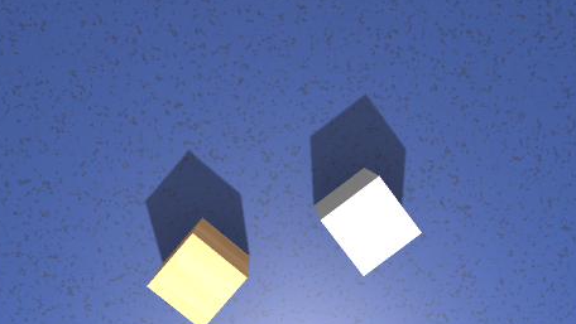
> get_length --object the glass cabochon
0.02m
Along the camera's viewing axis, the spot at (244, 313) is 0.3m out.
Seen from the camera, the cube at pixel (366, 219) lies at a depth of 0.26m.
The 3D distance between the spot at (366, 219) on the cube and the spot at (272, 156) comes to 0.07m.
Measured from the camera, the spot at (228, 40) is 0.28m away.
